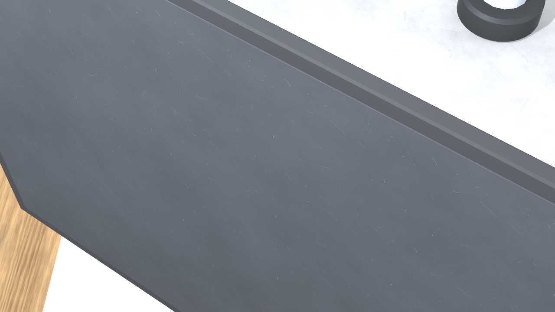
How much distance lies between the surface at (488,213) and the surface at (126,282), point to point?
55.7 cm
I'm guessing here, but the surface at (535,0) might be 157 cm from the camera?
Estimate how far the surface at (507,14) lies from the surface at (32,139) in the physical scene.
58.5 cm
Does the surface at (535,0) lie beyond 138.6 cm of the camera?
No
